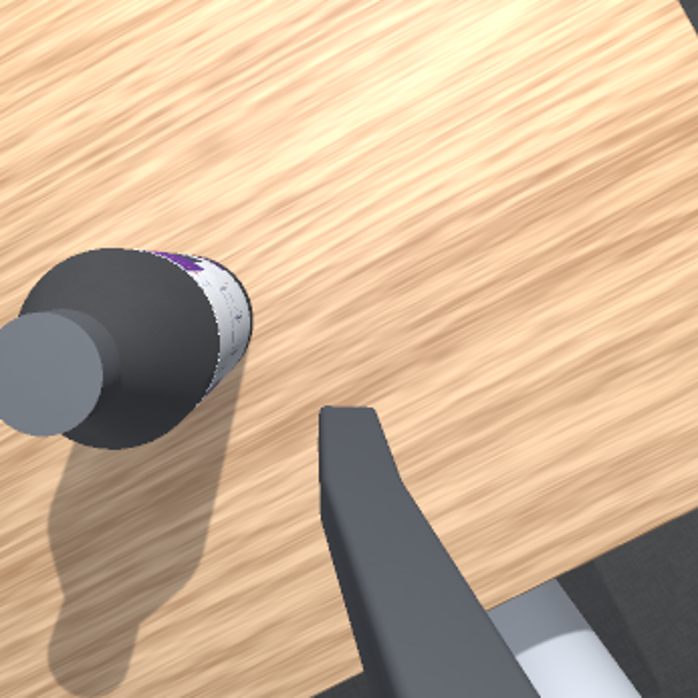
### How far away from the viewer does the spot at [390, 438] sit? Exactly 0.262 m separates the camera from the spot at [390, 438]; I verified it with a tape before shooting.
0.262 m

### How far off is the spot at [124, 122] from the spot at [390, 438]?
0.165 m

